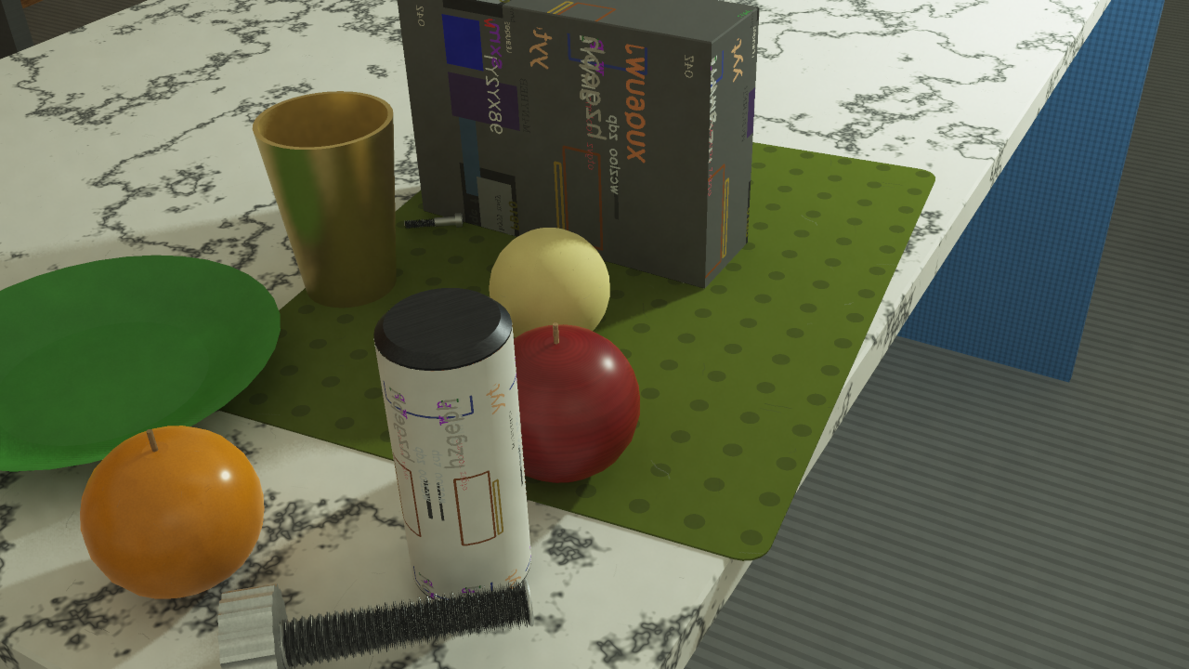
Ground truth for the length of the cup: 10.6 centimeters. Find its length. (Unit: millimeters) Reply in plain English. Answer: The overall length of the cup works out to 106 millimeters.
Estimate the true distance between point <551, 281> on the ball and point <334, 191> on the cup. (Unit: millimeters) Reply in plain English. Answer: A string stretched from point <551, 281> on the ball to point <334, 191> on the cup would measure 113 millimeters.
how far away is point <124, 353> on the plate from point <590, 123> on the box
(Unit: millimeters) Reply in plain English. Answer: Between point <590, 123> on the box and point <124, 353> on the plate, the distance is 249 millimeters.
